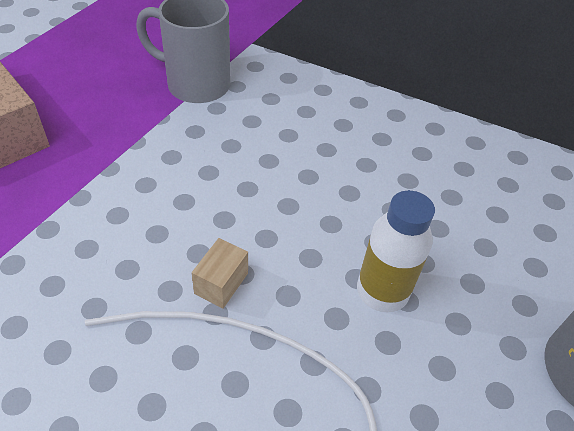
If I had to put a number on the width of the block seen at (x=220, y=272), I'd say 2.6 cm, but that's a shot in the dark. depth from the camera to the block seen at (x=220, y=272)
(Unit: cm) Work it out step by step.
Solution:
Actual size ≈ 3.8 cm
Edges: (202, 259), (239, 285)
Apparent size = √((239 - 202)² + (285 - 259)²) = 45 px
Focal length ≈ 560 px
Depth = focal length · actual size / apparent size = 560 · 3.8 / 45 = 47.3 cm
